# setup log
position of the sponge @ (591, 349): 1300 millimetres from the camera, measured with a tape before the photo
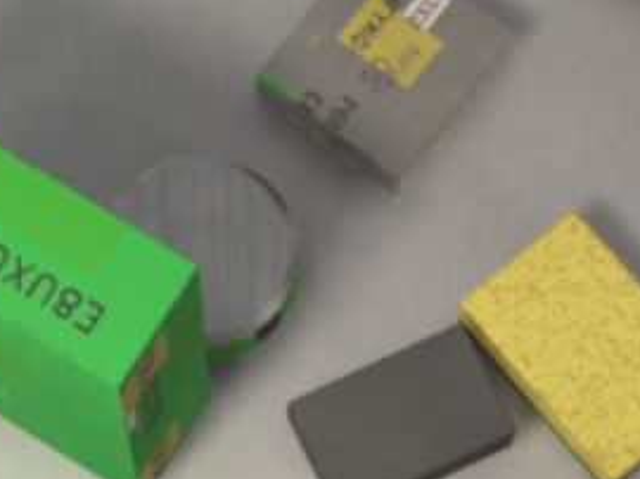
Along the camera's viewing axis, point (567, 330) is 1302 millimetres out.
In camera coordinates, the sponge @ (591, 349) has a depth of 1300 millimetres.
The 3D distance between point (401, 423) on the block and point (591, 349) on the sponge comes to 90 millimetres.
